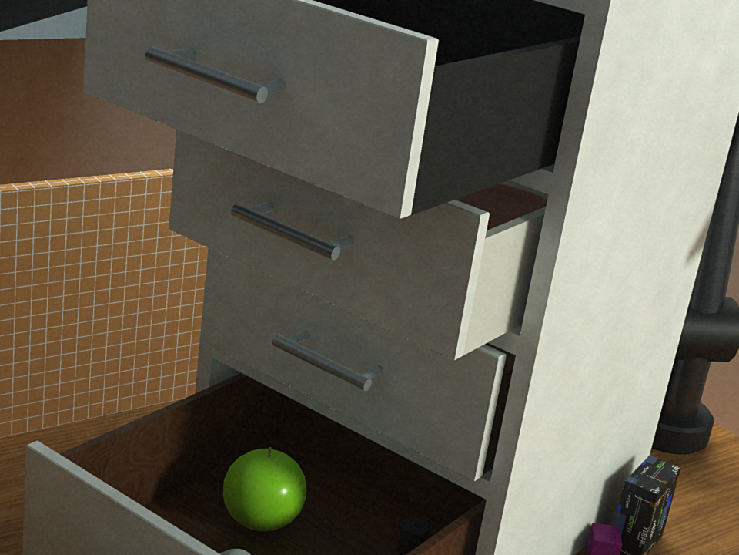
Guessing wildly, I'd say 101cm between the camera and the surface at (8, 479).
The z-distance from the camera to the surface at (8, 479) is 124cm.
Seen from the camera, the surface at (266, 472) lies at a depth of 116cm.
